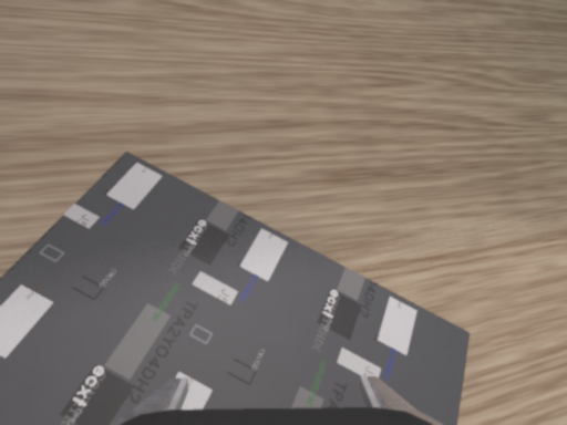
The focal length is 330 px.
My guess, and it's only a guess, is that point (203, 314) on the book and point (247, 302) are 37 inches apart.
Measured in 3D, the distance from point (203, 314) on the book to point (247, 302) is 0.8 inches.
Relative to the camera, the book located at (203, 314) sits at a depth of 6 inches.
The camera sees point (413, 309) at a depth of 7 inches.
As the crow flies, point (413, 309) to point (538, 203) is 6.1 inches.
